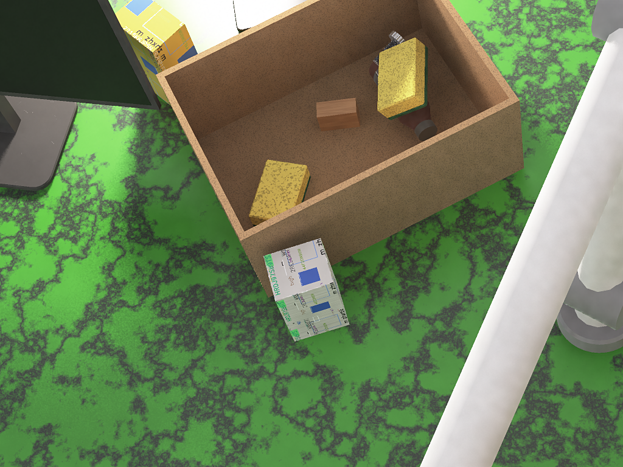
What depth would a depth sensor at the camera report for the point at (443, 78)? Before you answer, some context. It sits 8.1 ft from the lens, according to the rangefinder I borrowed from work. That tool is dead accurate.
8.1 ft

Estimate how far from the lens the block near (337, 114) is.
7.9 ft

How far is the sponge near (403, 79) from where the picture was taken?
7.6 ft

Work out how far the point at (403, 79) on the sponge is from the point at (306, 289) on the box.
1.5 ft

